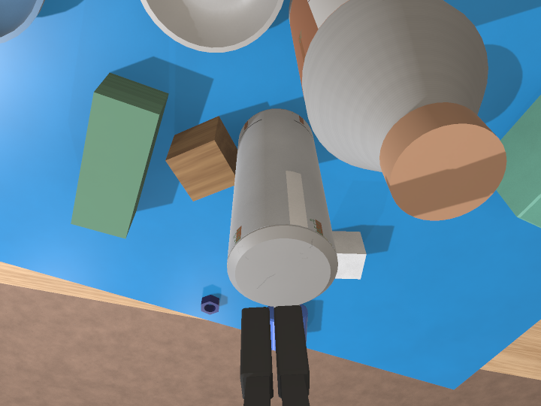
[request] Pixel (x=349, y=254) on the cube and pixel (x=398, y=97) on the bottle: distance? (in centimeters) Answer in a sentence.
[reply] They're about 22.9 centimetres apart.
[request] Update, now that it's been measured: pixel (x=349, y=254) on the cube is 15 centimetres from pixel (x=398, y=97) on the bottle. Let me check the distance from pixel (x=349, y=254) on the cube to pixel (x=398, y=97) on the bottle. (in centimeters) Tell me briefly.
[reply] Straight line: 15 centimetres.
